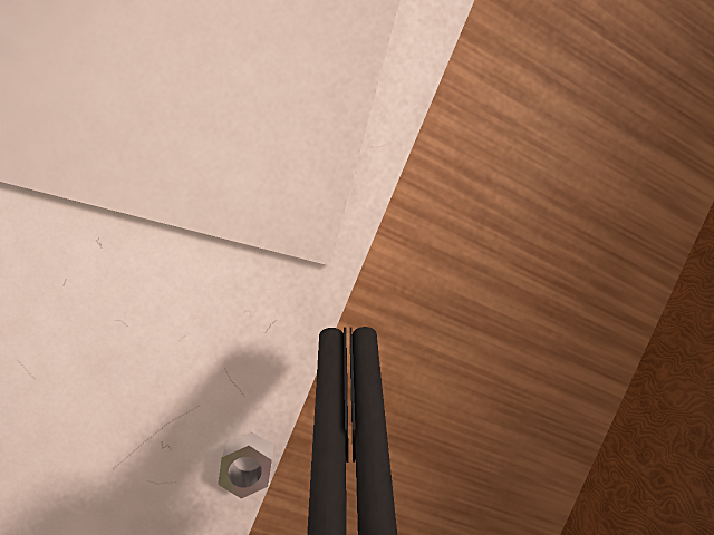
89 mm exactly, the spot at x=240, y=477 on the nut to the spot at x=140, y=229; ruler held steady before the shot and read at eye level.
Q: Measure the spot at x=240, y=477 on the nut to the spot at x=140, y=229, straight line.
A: I get 89 mm.
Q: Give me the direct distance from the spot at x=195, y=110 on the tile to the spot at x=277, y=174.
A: Straight line: 30 mm.
